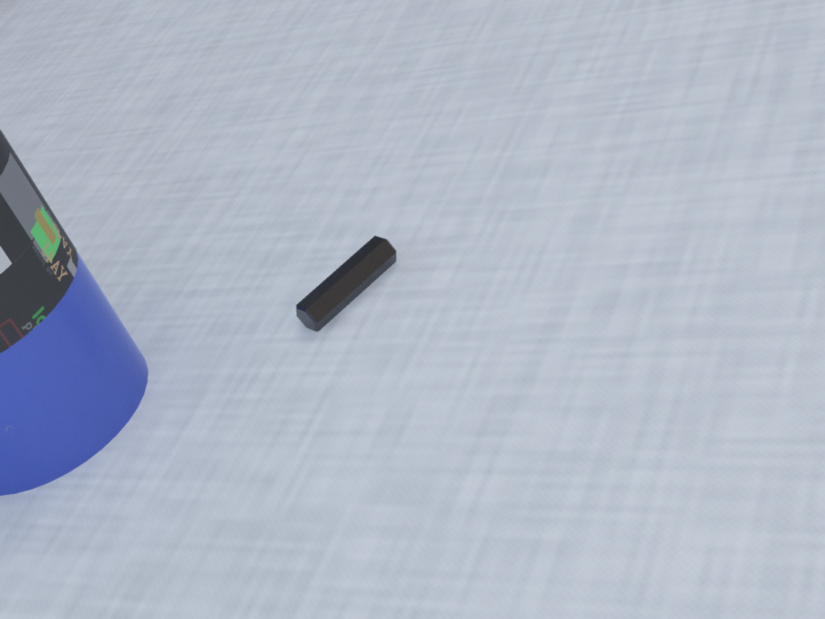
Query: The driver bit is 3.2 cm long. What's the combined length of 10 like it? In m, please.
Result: 0.32 metres
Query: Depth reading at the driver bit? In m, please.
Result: around 0.356 metres
